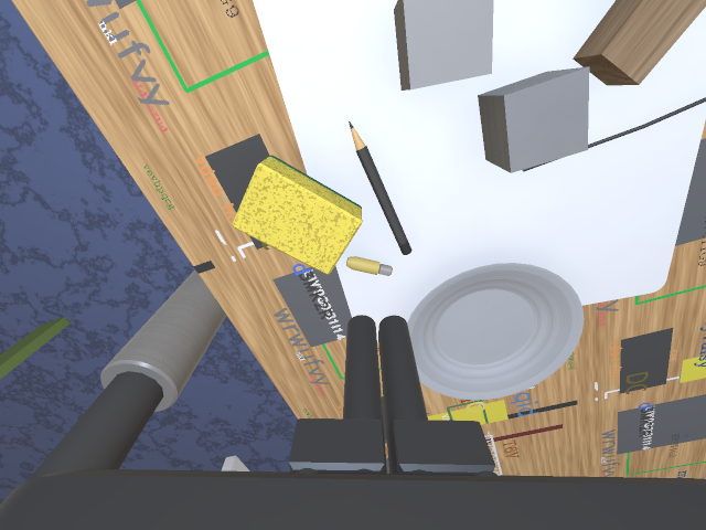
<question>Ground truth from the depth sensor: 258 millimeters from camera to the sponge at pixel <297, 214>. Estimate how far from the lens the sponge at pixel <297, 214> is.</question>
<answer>258 millimeters</answer>
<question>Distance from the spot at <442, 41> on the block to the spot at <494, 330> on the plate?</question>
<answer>284 millimeters</answer>
